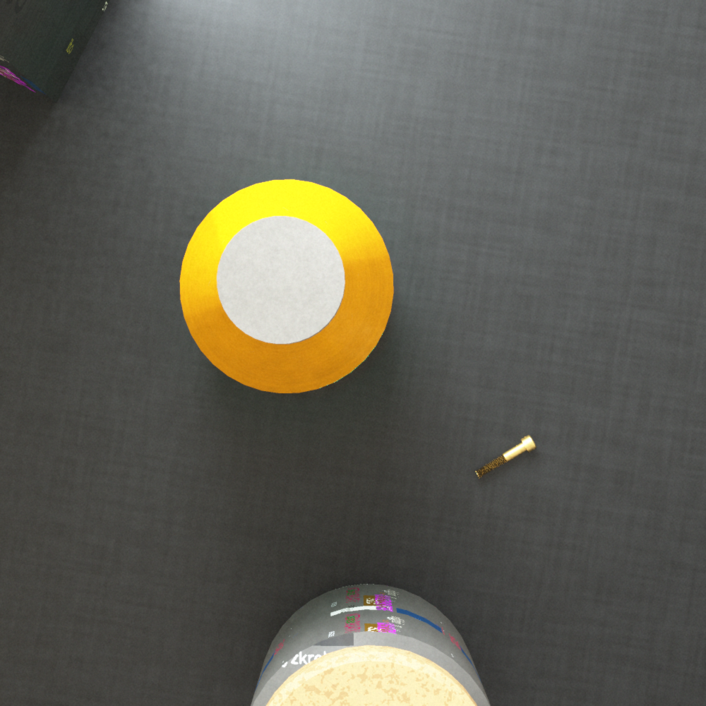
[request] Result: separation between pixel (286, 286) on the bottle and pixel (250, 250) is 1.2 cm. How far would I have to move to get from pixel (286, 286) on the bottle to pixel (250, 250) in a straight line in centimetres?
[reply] 1.2
